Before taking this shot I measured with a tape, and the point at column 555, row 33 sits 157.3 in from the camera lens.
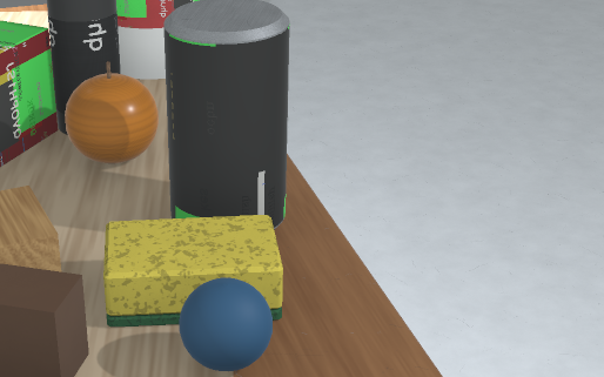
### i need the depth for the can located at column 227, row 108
About 29.3 in

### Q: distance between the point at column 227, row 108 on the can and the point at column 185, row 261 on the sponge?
About 4.5 in

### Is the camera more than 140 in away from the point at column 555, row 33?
Yes

